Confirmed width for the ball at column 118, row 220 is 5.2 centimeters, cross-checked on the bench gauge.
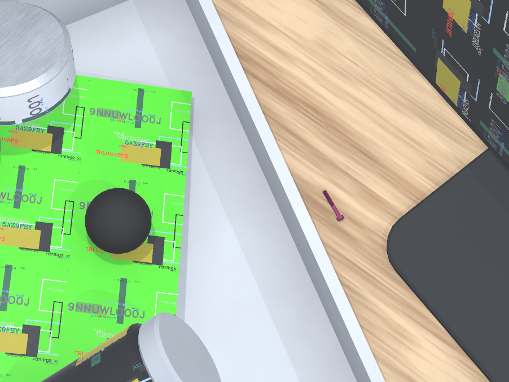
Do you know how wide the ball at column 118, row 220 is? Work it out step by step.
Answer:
Physical size = 5.2 cm (from the question)
There's nothing to calculate: the width is 5.2 cm.
